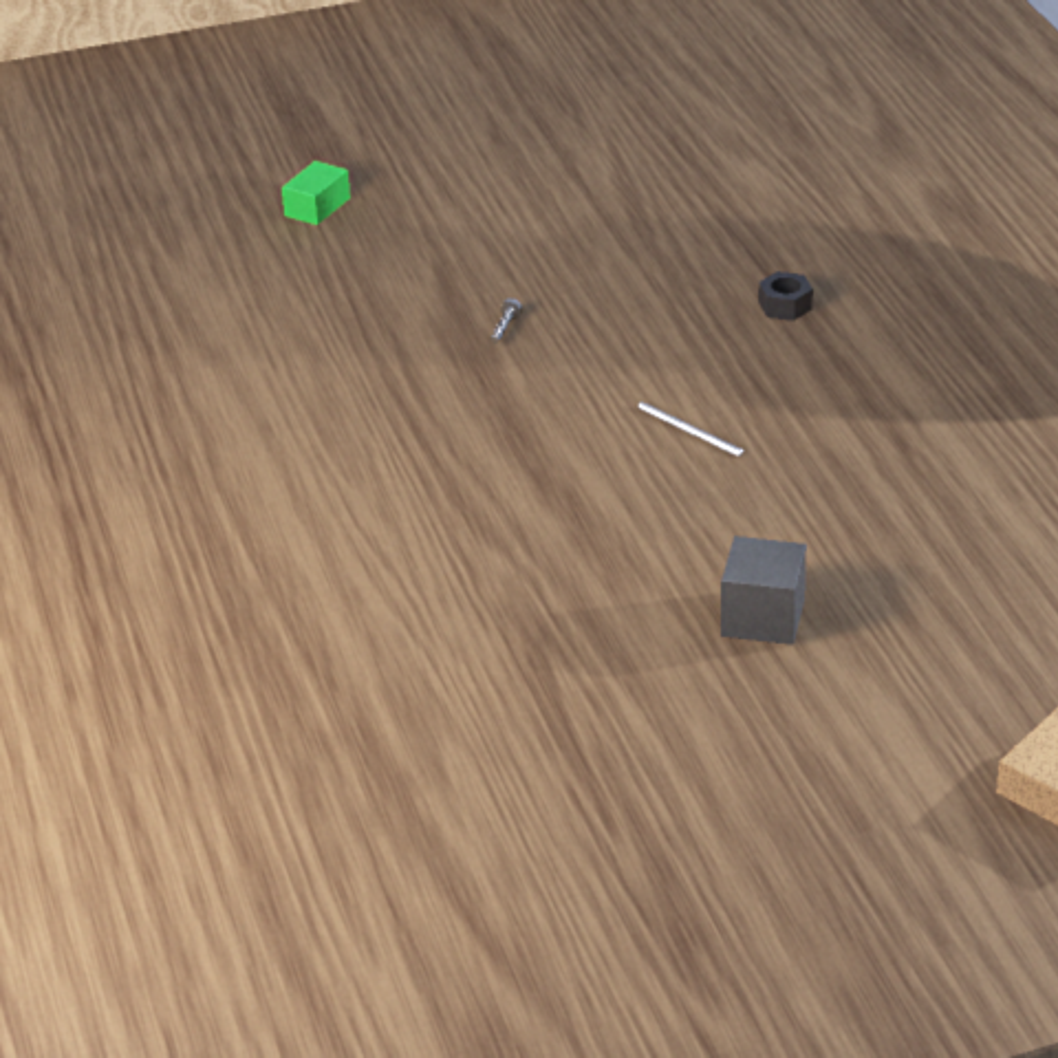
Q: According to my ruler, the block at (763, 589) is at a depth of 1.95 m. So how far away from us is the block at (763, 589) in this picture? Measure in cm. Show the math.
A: Depth = 195.0 cm (given)
There's nothing to calculate: the depth is 195.0 cm.
